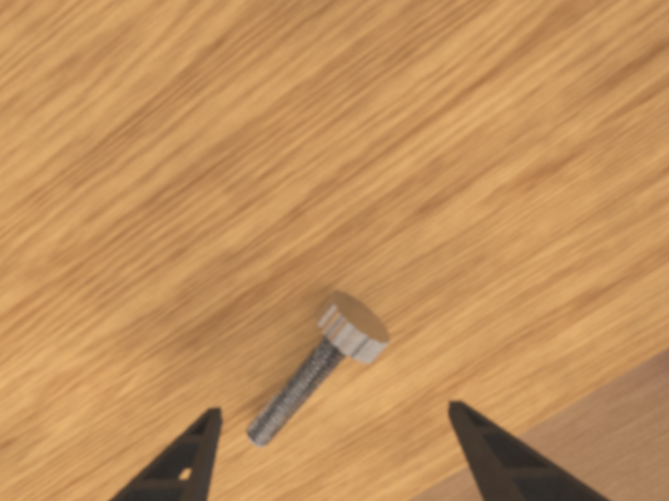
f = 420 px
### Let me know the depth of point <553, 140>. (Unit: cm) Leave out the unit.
16.4

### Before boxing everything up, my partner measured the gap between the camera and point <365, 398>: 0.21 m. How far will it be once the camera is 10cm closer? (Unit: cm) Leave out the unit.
11

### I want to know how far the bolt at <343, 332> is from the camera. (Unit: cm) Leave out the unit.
14.8

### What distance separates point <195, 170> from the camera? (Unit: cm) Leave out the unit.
12.8

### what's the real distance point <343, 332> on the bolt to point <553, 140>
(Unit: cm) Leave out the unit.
10.5

